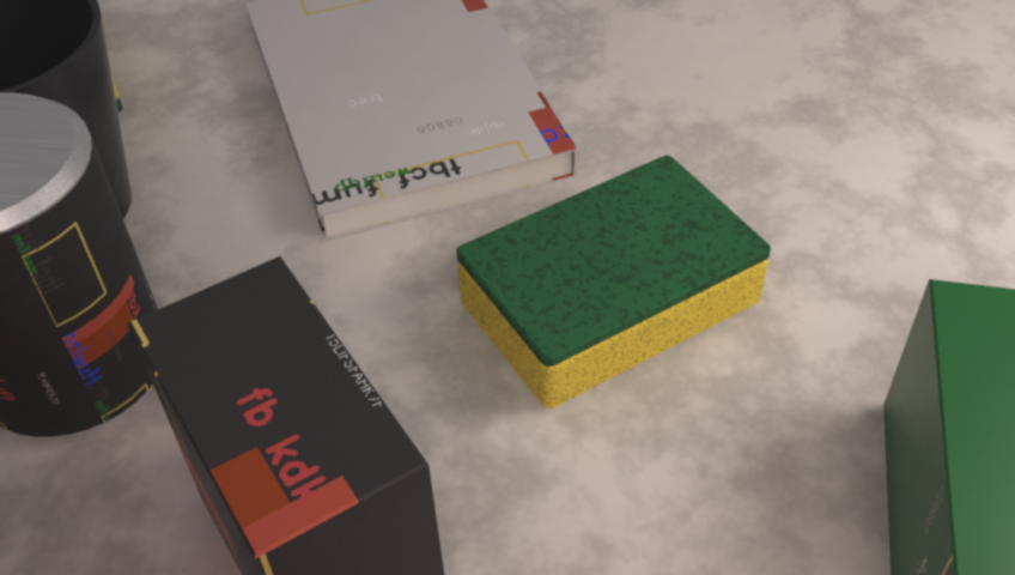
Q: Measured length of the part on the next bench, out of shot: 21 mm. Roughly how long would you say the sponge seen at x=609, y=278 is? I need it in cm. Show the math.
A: Depth ≈ 43.9 cm
Opposite edges: (488, 336), (732, 210)
Size in the image = √((732 − 488)² + (336 − 210)²) = 275 px
Focal length ≈ 1110 px
Physical size = depth × size in the image / focal length = 43.9 × 275 / 1110 = 10.9 cm
